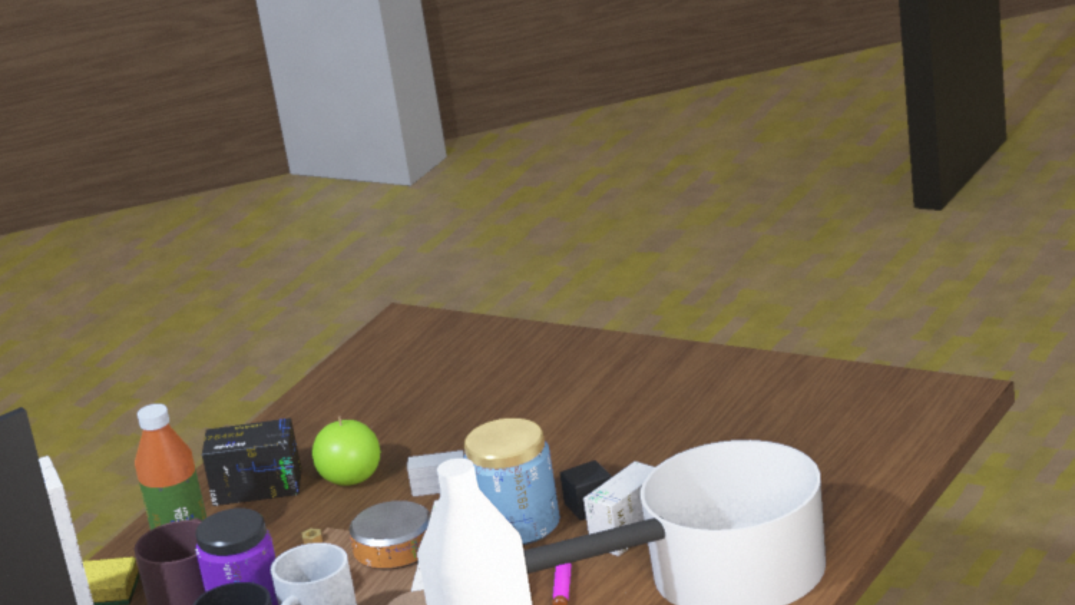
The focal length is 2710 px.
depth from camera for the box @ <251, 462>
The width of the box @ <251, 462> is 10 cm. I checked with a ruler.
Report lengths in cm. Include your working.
True size = 10.0 cm (your figure)
Edges: (205, 468), (299, 455)
Size in the image = √((299 - 205)² + (468 - 455)²) = 95 px
Distance = focal length × true size / size in the image = 2710 × 10.0 / 95 = 285.3 cm
